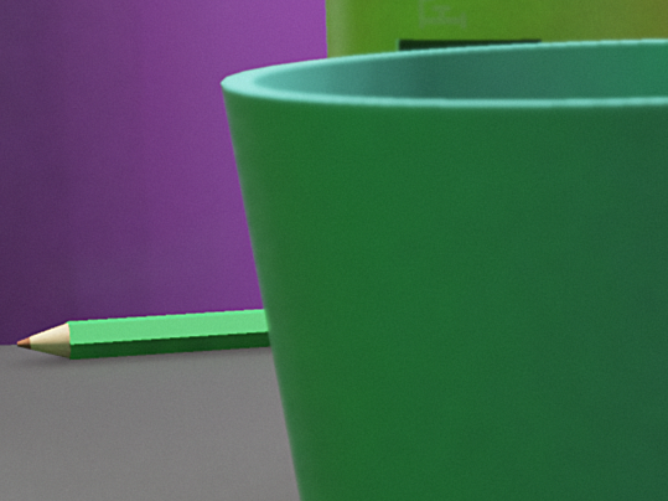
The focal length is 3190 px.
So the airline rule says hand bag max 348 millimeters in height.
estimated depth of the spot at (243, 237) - 720 millimeters
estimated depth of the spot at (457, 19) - 421 millimeters
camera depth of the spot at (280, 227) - 309 millimeters
